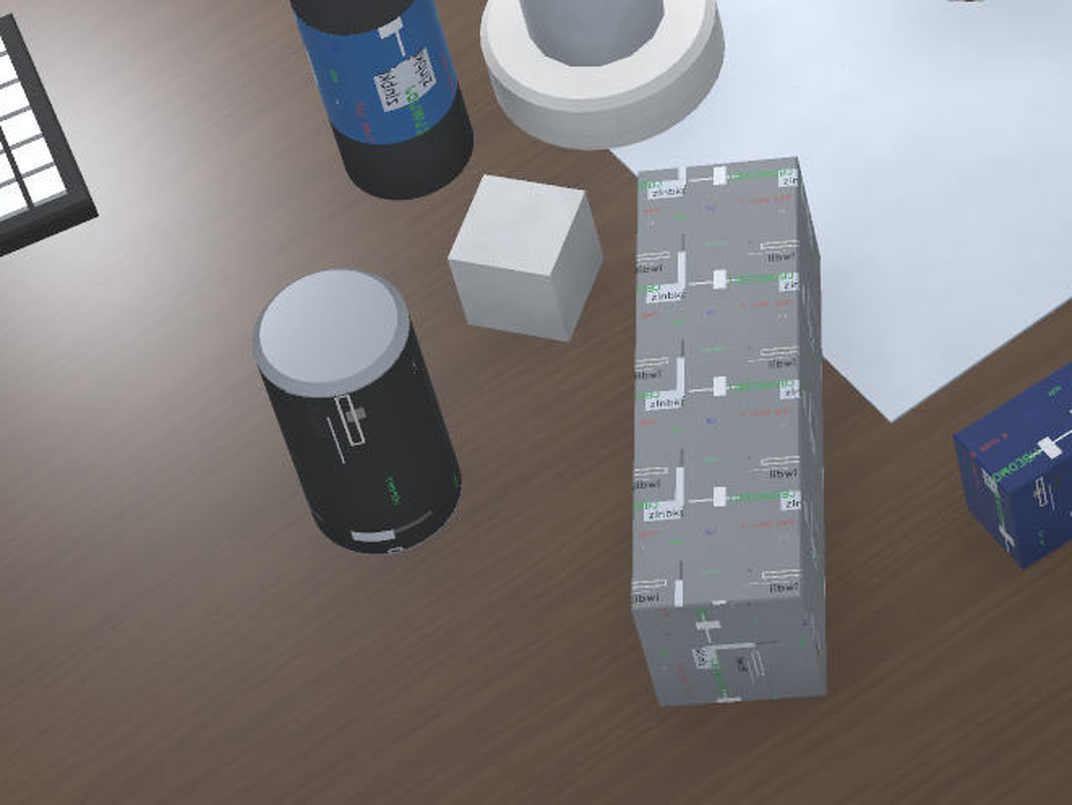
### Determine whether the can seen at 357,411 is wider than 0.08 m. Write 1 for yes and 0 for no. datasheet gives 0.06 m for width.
0

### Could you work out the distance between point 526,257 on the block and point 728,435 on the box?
~0.14 m

